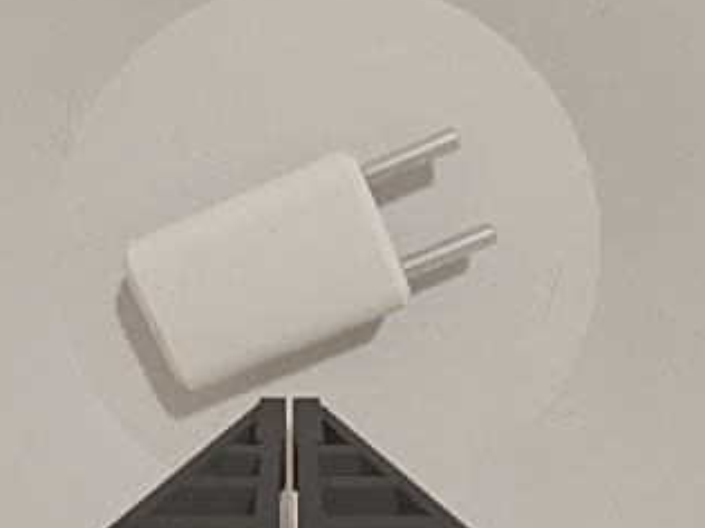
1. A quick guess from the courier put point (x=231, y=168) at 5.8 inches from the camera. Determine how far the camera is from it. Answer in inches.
Estimated at 5.1 inches.
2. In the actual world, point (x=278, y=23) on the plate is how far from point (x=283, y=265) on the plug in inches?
It's about 1.8 inches.
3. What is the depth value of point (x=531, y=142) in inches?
About 5.2 inches.
